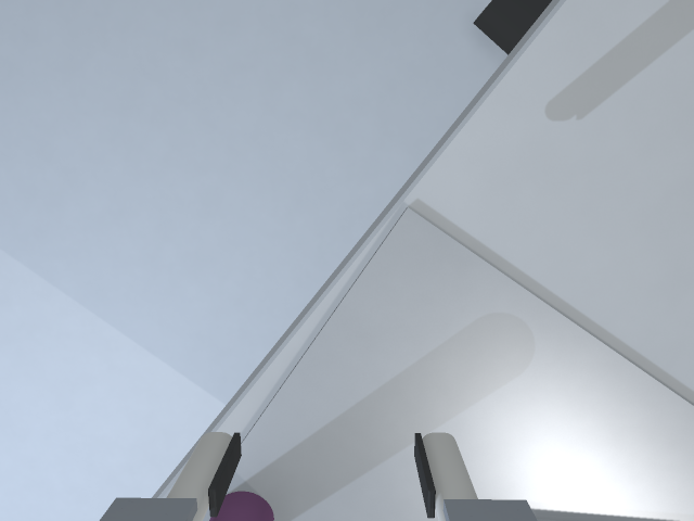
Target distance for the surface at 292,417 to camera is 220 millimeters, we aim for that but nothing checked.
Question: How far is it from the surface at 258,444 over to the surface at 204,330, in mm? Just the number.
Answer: 889

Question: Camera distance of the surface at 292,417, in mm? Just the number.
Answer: 240

